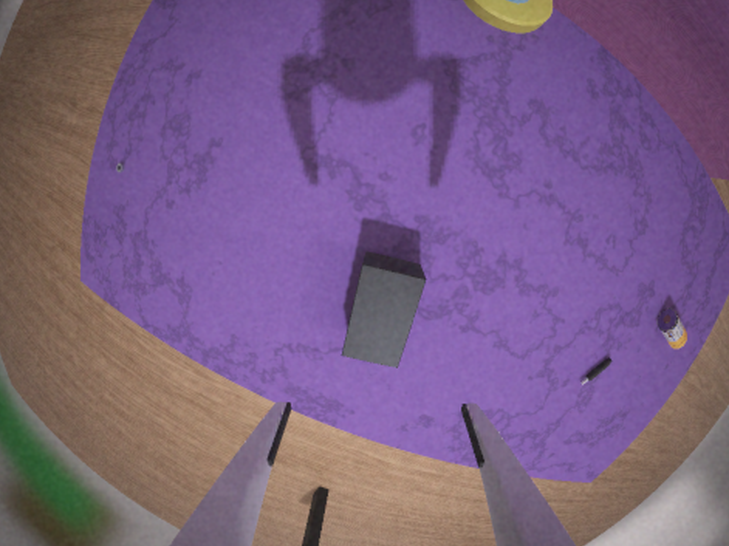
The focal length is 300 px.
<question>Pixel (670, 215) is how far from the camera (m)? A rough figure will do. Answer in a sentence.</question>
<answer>The range from the camera to pixel (670, 215) is 0.22 m.</answer>
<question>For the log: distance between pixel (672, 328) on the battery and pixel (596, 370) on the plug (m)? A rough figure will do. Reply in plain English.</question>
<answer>Straight-line distance, pixel (672, 328) on the battery to pixel (596, 370) on the plug: 0.12 m.</answer>
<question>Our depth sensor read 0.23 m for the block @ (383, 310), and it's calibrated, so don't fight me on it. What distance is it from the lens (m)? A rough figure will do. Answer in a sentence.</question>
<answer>In camera coordinates, the block @ (383, 310) has a depth of 0.23 m.</answer>
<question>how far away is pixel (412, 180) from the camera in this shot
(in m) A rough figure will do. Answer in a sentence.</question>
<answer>The camera sees pixel (412, 180) at a depth of 0.24 m.</answer>
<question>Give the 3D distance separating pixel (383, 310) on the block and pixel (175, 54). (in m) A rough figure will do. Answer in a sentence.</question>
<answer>The segment joining pixel (383, 310) on the block and pixel (175, 54) has a length of 0.34 m.</answer>
